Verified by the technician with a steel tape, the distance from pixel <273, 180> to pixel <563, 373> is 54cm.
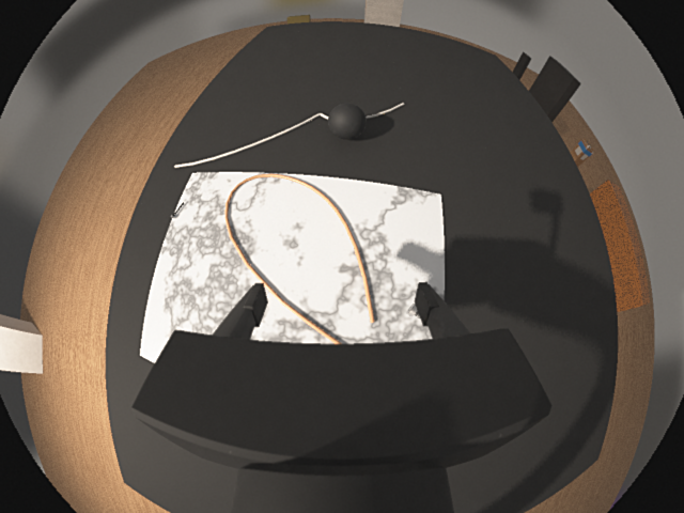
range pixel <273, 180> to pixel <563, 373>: 54cm
